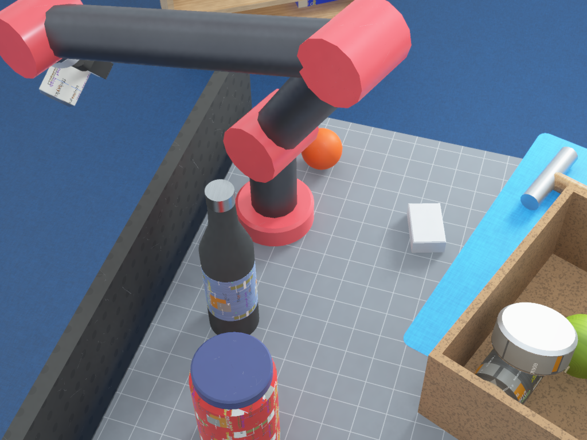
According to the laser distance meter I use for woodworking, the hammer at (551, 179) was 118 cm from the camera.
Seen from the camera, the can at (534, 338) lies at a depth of 92 cm.
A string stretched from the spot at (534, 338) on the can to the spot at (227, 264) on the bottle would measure 33 cm.
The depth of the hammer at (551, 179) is 118 cm.
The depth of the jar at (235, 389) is 84 cm.
